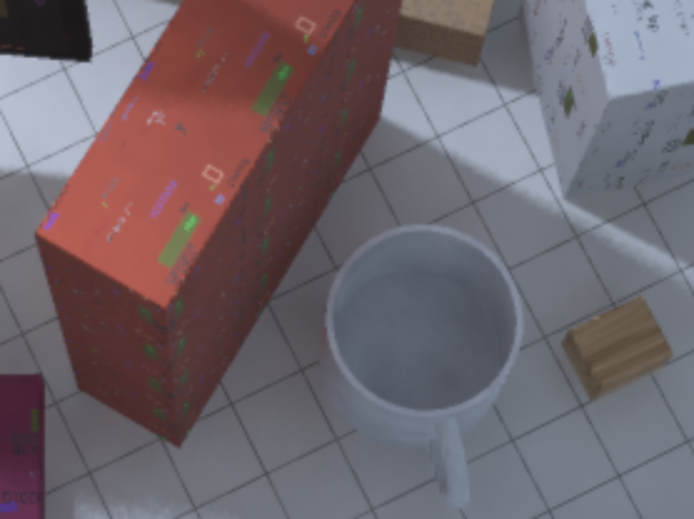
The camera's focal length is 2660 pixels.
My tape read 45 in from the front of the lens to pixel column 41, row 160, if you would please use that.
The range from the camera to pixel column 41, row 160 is 45 in.
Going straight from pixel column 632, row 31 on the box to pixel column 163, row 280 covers 9.7 in.
